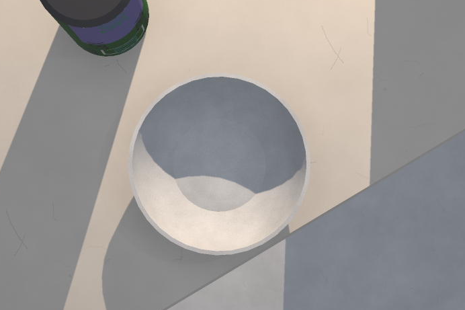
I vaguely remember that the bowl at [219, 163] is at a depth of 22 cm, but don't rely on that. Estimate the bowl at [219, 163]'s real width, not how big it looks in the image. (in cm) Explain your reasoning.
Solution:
Distance: about 63.6 cm
Opposite edges: (154, 228), (283, 99)
Size in pixels = sqrt((283 - 154)^2 + (228 - 99)^2) = 182 px
Focal length: about 850 px
Actual size = distance * size in pixels / focal length = 63.6 * 182 / 850 = 13.6 cm
